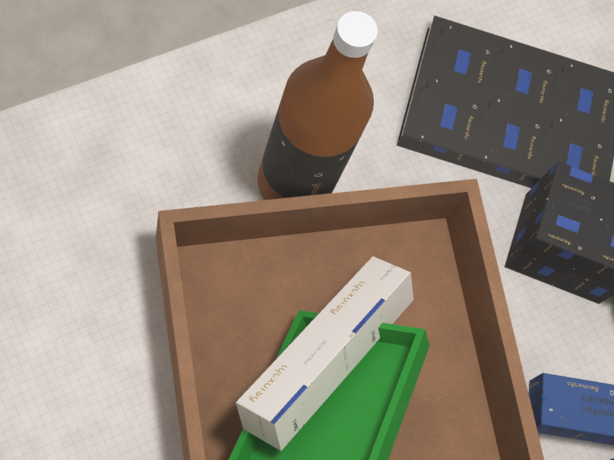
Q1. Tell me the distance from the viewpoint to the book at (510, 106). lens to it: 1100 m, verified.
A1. It looks closer to 1121 millimetres, so I'd double-check that 1100 m.

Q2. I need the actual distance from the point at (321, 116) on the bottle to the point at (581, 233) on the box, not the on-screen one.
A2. 291 millimetres

